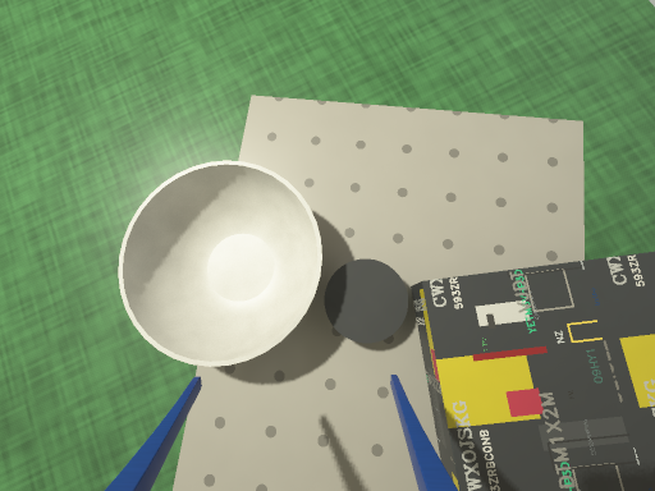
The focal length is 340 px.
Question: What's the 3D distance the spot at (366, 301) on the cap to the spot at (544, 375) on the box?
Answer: 4.5 inches

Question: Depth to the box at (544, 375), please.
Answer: 7.9 inches

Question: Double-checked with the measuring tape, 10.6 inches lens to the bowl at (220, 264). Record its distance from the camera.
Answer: 10.6 inches

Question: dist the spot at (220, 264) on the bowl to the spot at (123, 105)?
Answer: 7.1 inches

